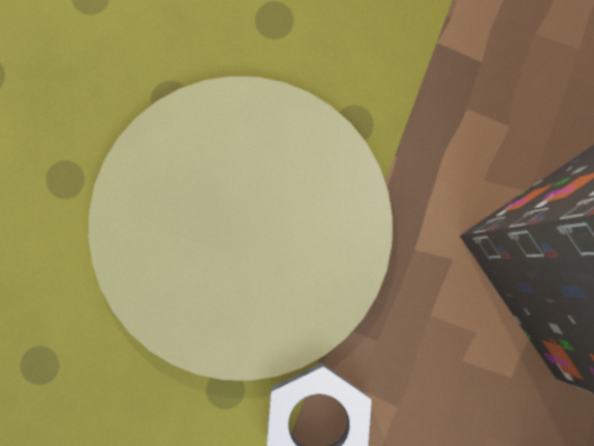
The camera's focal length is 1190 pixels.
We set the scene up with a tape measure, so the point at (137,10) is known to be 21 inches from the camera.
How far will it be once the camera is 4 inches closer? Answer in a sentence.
Going by the figure you gave, it's 17 inches.
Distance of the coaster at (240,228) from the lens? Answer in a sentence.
The depth is 20.7 inches.
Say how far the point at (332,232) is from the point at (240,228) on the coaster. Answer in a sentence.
I get 1.6 inches.
